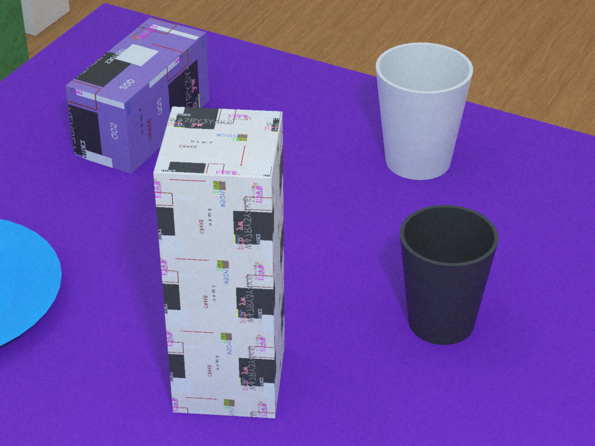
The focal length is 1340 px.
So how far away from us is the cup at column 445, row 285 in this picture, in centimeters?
93.8 centimetres.
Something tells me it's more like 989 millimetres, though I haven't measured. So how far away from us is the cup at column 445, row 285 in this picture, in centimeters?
93.8 centimetres.
